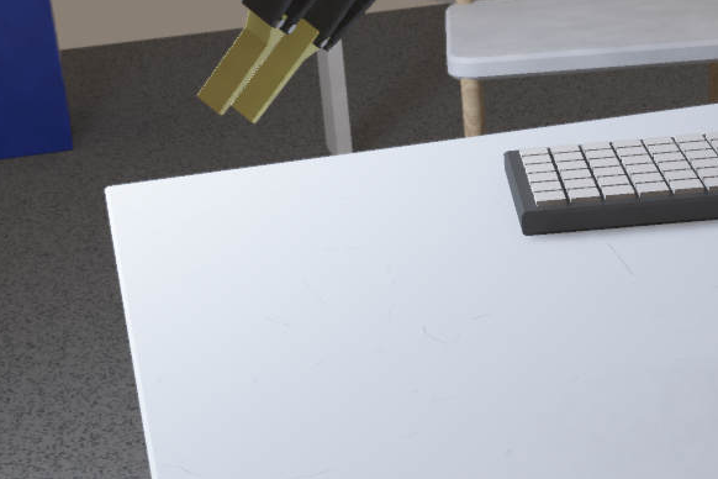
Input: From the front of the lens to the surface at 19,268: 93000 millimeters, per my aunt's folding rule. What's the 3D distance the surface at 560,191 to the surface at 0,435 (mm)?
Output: approximately 1524 millimeters
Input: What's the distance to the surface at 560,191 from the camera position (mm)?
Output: approximately 916 millimeters
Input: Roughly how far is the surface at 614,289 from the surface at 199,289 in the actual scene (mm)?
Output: approximately 217 millimeters
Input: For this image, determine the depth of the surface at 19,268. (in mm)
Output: That 93000 millimeters doesn't fit this picture. I'd estimate 2978 millimeters.
